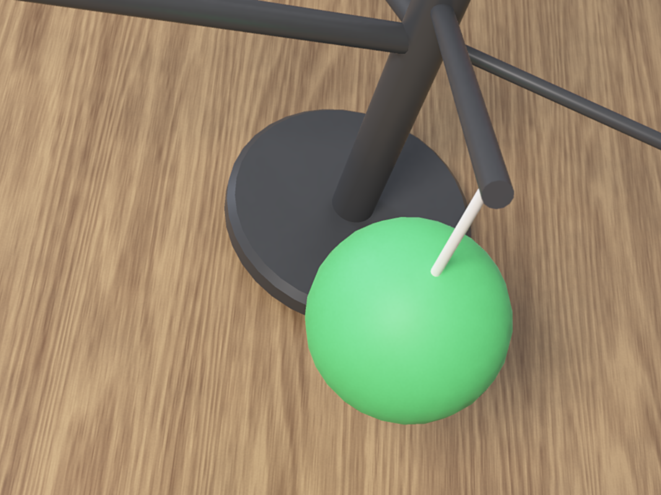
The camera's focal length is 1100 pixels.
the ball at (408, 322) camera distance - 30.4 cm
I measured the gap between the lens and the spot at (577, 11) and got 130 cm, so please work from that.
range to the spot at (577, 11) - 130 cm
